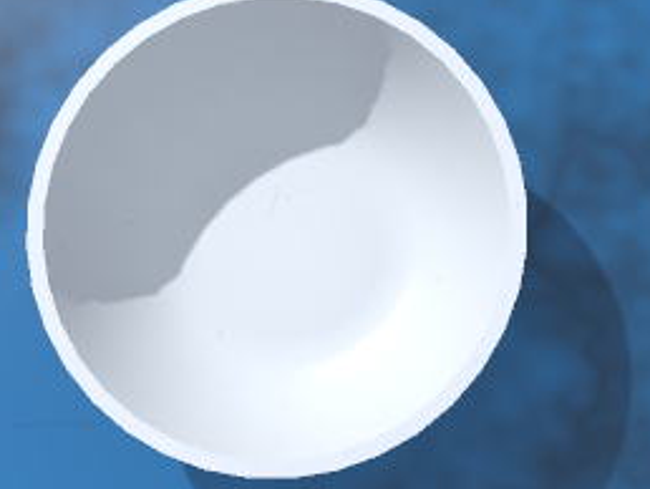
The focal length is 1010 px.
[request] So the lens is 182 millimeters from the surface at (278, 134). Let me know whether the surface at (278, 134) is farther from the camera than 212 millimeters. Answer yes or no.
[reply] No.
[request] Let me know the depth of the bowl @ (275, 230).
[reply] 179 millimeters.
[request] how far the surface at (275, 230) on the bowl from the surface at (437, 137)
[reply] 32 millimeters.
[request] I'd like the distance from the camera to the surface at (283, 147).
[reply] 181 millimeters.
